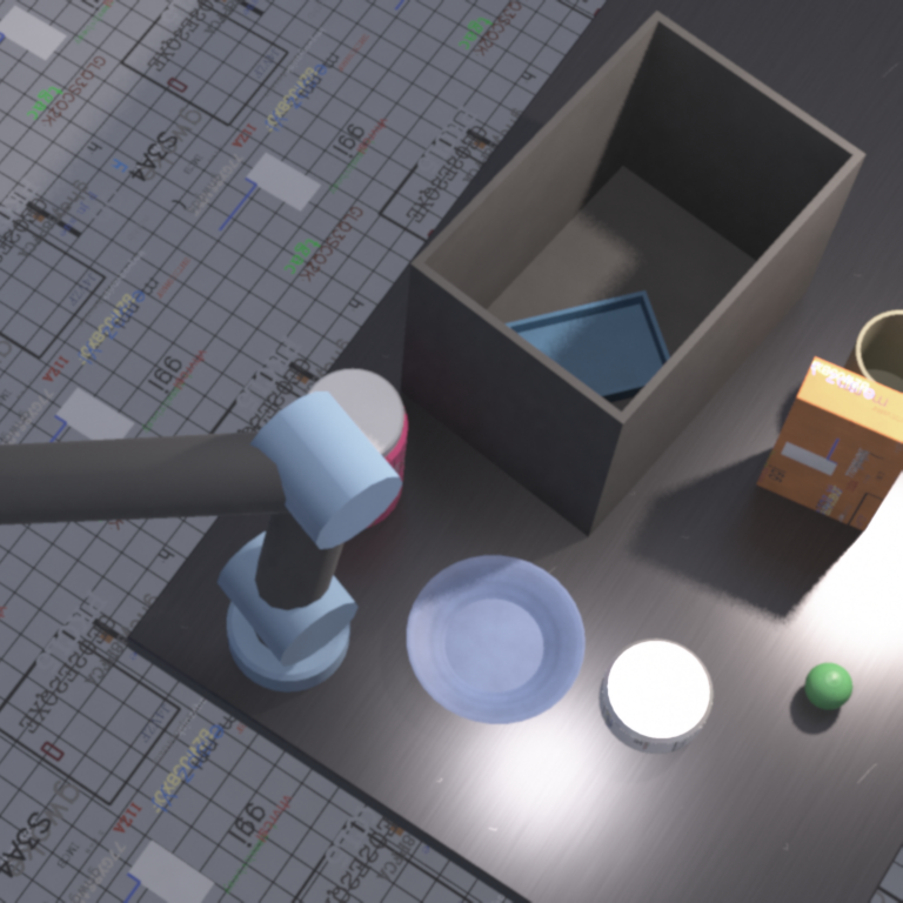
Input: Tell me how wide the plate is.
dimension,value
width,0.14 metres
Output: 0.14 metres wide.
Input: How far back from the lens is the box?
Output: The camera is 1.72 metres from the box.
